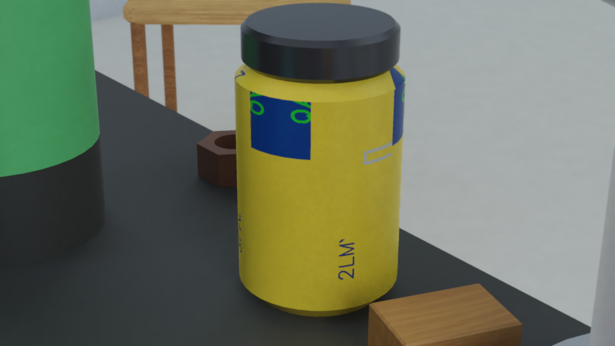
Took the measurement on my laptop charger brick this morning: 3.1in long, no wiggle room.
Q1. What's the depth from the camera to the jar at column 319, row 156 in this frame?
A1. 13.9in

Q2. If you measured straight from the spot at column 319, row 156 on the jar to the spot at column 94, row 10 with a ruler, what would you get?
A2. 135.4in

